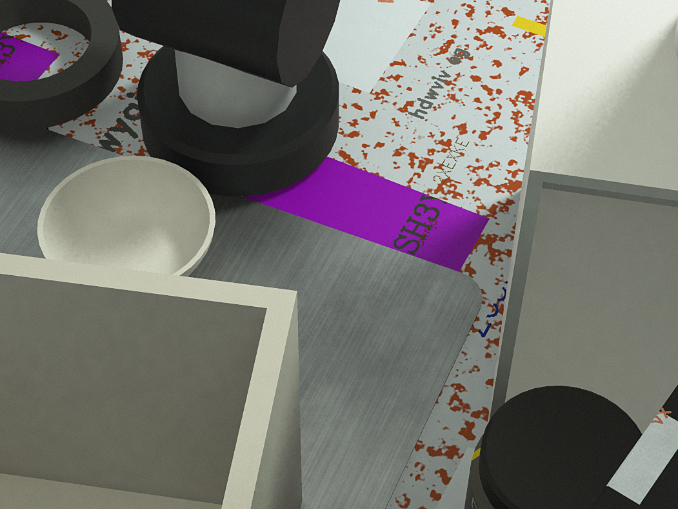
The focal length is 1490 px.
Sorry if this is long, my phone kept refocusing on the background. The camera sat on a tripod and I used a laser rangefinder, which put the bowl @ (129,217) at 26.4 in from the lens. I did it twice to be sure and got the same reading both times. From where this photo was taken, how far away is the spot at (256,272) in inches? 25.8 in.
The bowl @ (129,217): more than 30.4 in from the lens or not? Nope
